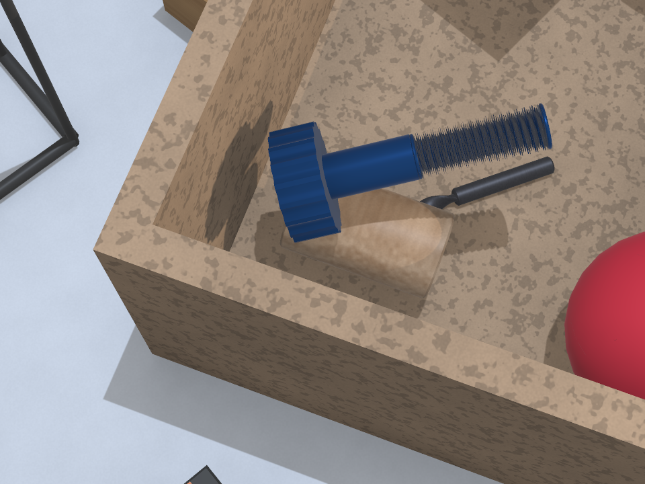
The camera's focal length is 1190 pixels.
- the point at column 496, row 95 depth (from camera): 18.7 in
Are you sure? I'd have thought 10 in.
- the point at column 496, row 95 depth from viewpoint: 18.7 in
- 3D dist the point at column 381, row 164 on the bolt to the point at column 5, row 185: 6.3 in
